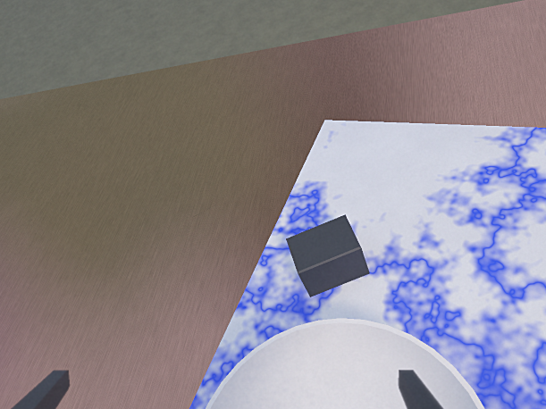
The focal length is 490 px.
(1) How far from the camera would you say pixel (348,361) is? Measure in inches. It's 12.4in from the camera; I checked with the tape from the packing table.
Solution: 12.4in
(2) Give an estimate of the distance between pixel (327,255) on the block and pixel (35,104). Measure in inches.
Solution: 23.1in
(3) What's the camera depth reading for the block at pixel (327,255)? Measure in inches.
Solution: 14.1in
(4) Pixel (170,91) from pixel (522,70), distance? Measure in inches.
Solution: 16.2in
